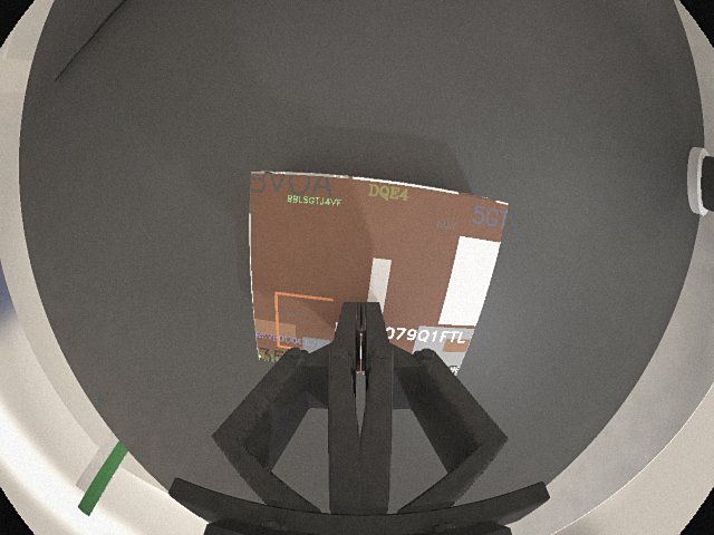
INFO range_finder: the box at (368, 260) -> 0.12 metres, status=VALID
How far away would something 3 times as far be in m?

It works out to 0.36 metres.

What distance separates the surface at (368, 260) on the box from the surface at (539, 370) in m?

It comes to 0.22 metres.

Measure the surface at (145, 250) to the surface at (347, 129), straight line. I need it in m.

It comes to 0.19 metres.

